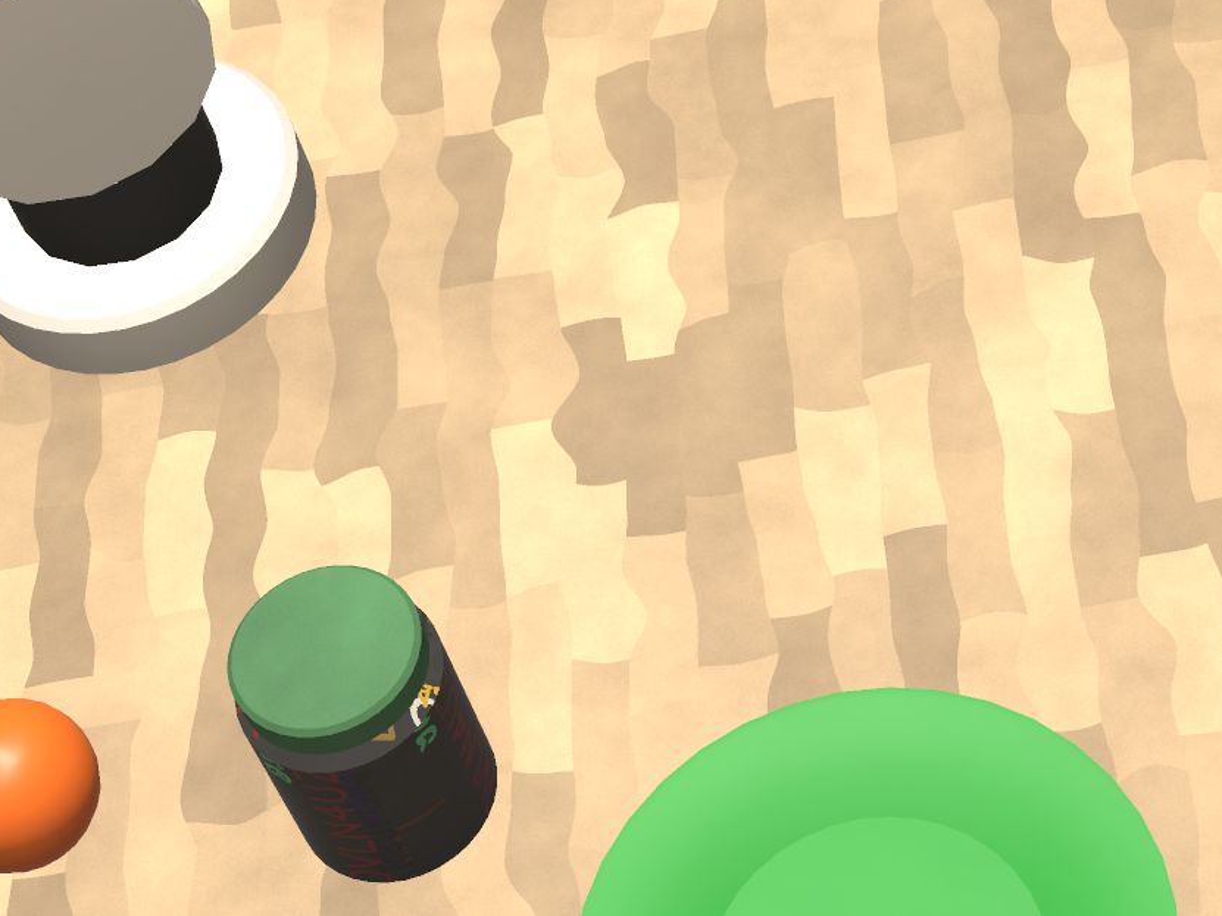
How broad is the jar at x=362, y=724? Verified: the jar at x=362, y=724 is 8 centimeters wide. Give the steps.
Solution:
Actual span = 8.0 cm (from the question)
So the width is 8.0 cm.
